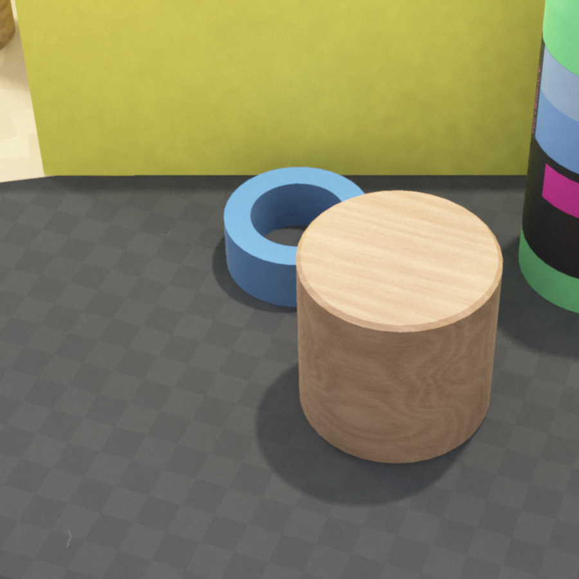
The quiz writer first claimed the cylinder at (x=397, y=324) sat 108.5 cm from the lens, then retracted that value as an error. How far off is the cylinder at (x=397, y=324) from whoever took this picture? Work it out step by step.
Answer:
Physical size ≈ 5.8 cm
Endpoints: (298, 326), (496, 326)
Size in the image = 496 − 298 = 198 px
Focal length ≈ 1580 px
Distance = focal length × physical size ÷ size in the image = 1580 × 5.8 ÷ 198 = 46.3 cm
